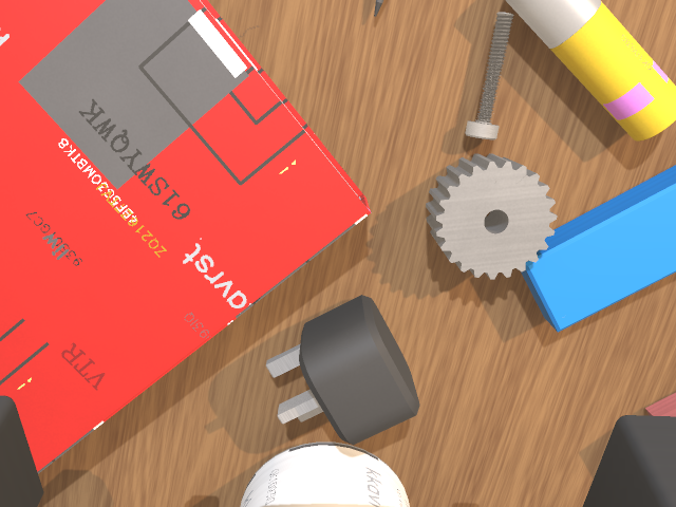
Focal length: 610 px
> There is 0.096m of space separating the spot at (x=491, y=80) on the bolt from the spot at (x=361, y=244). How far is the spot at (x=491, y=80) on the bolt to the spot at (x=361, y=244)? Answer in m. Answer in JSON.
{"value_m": 0.096}
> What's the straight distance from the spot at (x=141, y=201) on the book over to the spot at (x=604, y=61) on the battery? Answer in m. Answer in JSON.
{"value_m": 0.201}
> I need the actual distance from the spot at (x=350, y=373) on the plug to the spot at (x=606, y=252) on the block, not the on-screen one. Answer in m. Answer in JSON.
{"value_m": 0.13}
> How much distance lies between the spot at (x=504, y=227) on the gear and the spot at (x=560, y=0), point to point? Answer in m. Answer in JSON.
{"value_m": 0.095}
